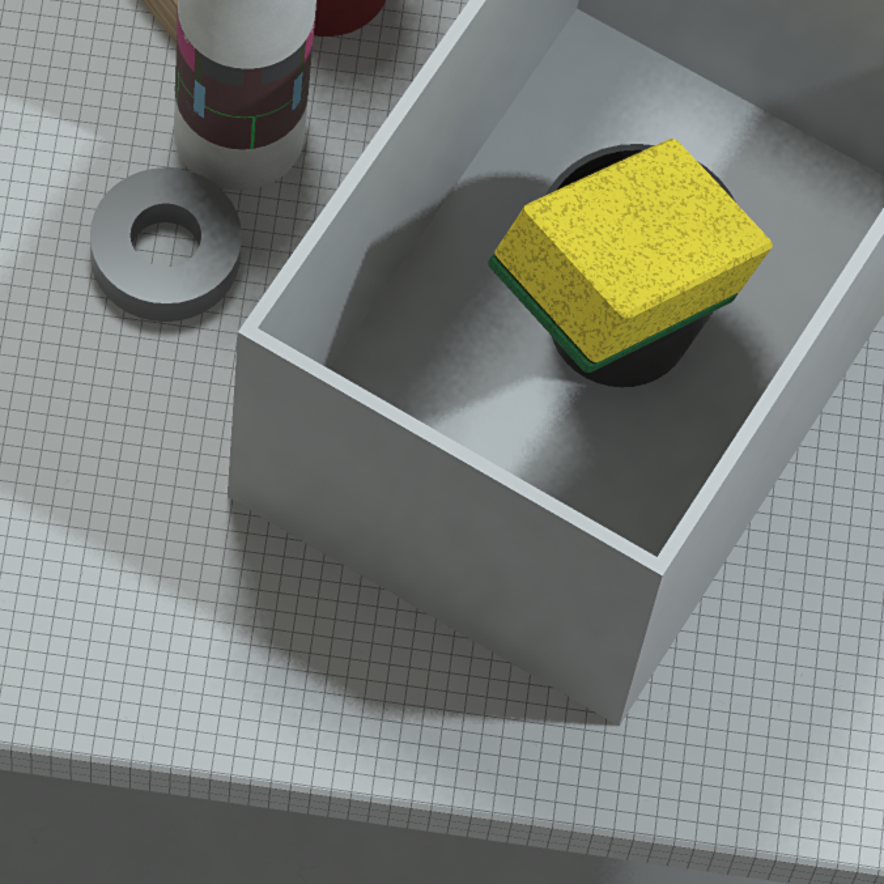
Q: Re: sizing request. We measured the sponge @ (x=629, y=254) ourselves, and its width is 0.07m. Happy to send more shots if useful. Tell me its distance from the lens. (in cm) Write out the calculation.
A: Physical span ~ 7.0 cm (given)
Opposite edges: (590, 175), (669, 333)
Span in the image = sqrt((669 - 590)**2 + (333 - 175)**2) = 177 px
Focal length ~ 4750 px
Distance from the camera = focal length * physical span / span in the image = 4750 * 7.0 / 177 = 187.9 cm
